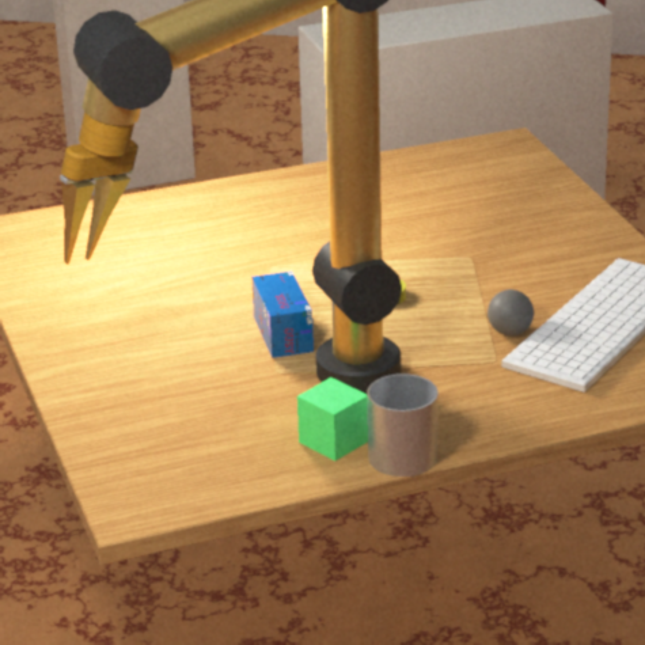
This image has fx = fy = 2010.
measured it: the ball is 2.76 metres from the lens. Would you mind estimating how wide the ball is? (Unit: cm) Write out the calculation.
Depth = 276.0 cm (as stated)
Edge pixels: (488, 312), (532, 312)
Size in pixels = 532 − 488 = 44 px
True size = depth × size in pixels / focal length = 276.0 × 44 / 2010 = 6.0 cm
